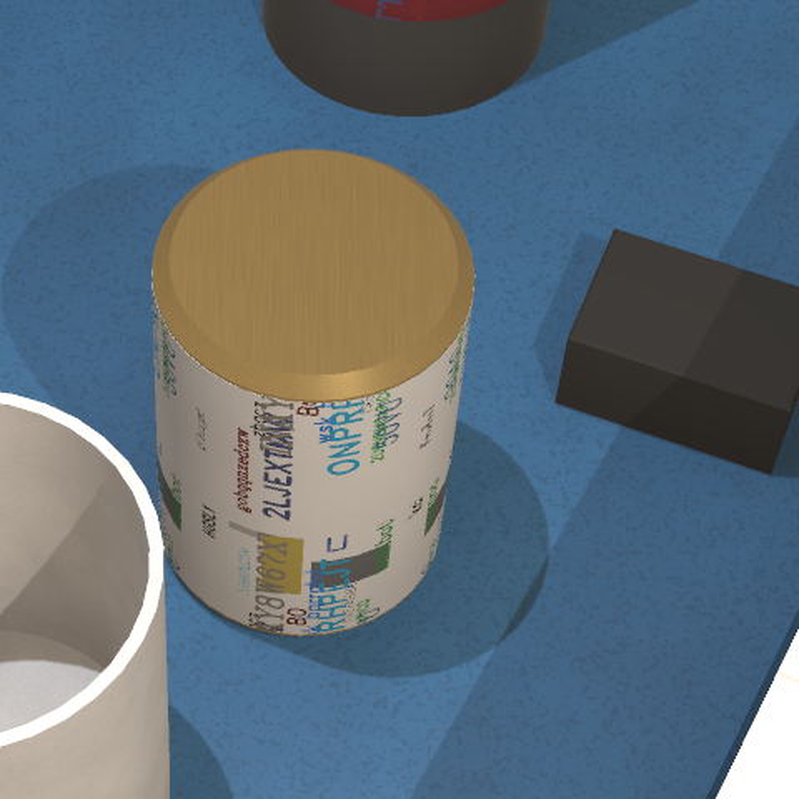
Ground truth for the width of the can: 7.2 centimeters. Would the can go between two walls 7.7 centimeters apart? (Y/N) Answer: Y
